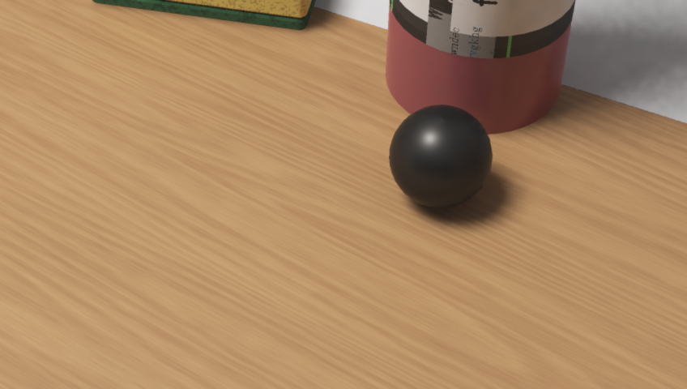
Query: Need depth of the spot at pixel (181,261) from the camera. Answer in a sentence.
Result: The range from the camera to the spot at pixel (181,261) is 52.6 centimeters.
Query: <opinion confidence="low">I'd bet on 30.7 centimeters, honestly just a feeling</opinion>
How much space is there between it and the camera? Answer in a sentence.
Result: In camera coordinates, the spot at pixel (181,261) has a depth of 52.6 centimeters.
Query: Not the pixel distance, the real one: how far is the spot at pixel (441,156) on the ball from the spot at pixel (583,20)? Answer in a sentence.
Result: In the real scene, the spot at pixel (441,156) on the ball and the spot at pixel (583,20) are separated by 15.3 centimeters, point to point.
